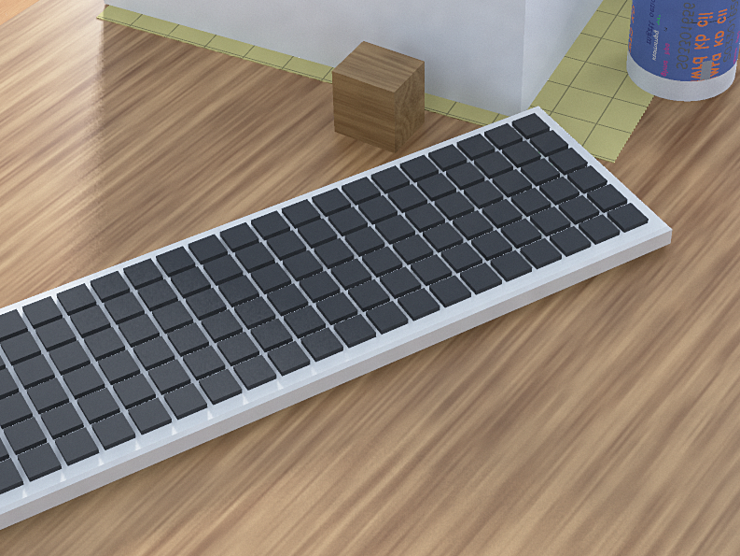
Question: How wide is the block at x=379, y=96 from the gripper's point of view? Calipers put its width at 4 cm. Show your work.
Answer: True span: about 4.0 cm (your figure)
Answer: 4.0 cm
